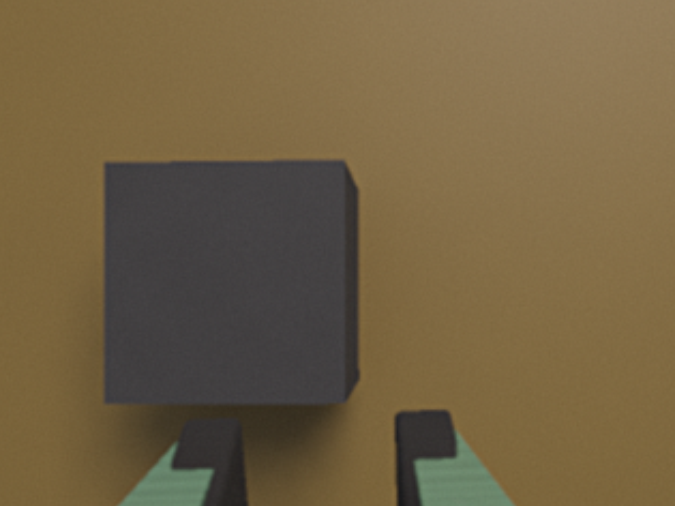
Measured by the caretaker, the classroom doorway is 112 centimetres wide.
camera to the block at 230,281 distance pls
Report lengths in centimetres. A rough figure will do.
16 centimetres.
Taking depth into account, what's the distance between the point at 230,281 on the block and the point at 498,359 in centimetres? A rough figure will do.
7 centimetres.
